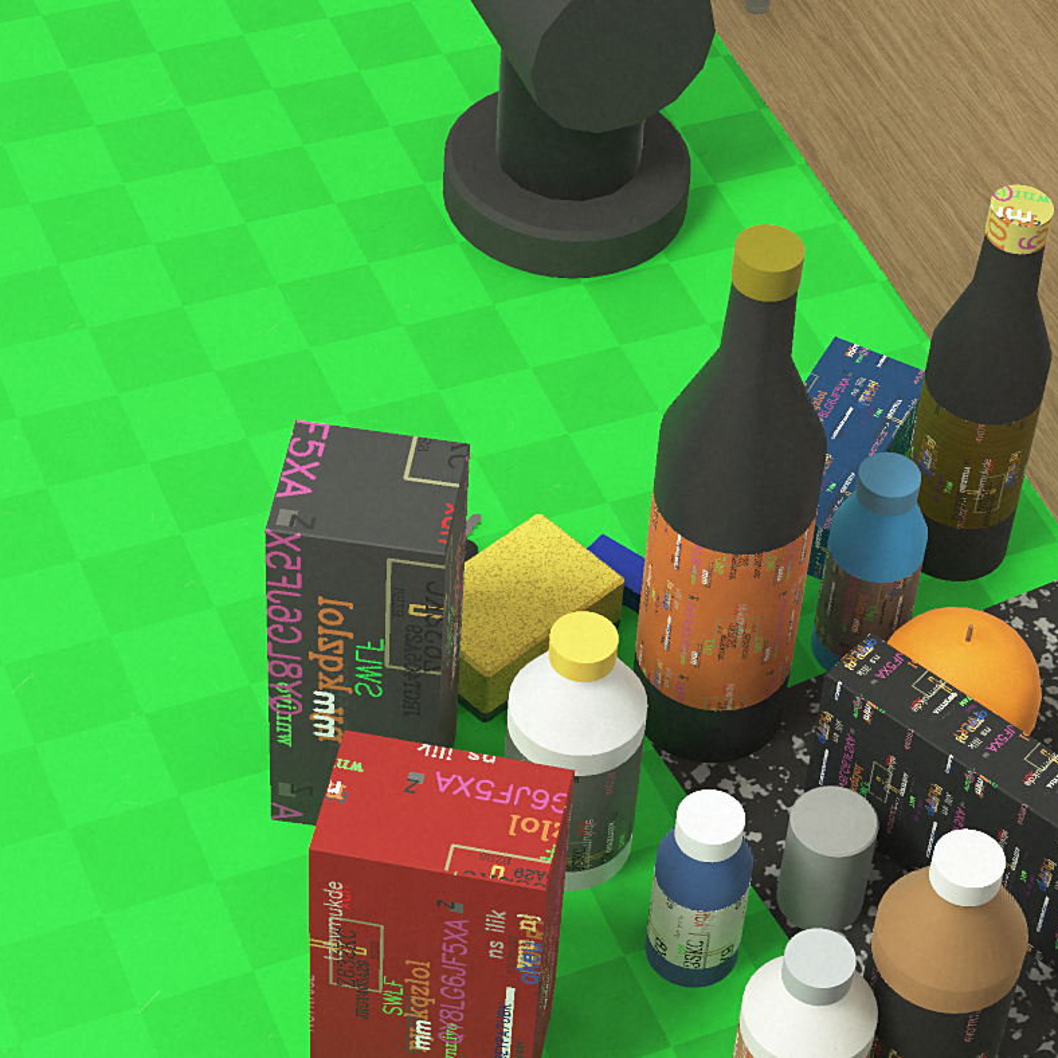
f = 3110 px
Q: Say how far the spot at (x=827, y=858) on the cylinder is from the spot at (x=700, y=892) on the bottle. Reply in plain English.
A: Looks like 0.07 meters.
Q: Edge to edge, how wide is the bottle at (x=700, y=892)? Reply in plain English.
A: Maybe 0.04 meters.
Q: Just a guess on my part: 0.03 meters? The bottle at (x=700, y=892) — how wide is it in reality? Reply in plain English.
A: Maybe 0.04 meters.
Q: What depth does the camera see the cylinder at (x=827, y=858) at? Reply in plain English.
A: 1.4 meters.
